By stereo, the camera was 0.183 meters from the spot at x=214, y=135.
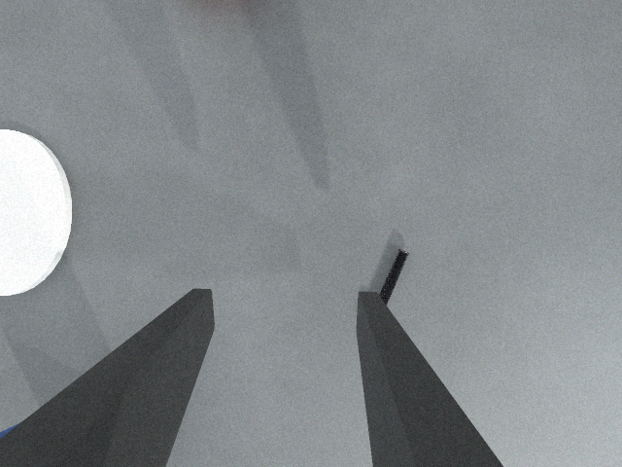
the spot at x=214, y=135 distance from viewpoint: 0.183 meters
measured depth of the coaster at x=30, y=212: 0.205 meters
